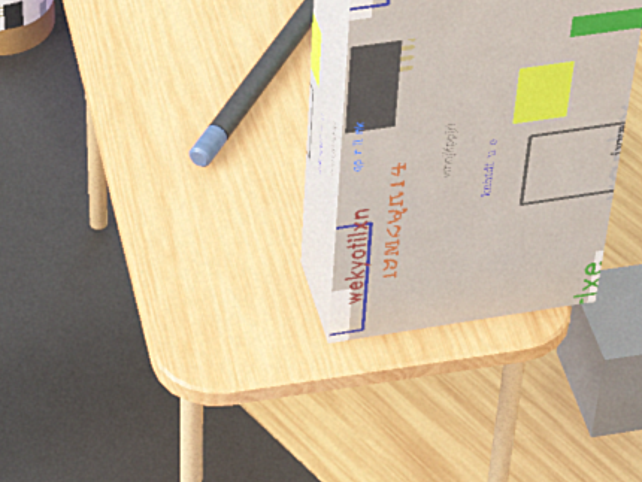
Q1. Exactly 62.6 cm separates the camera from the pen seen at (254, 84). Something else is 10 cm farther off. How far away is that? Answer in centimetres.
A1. 72.6

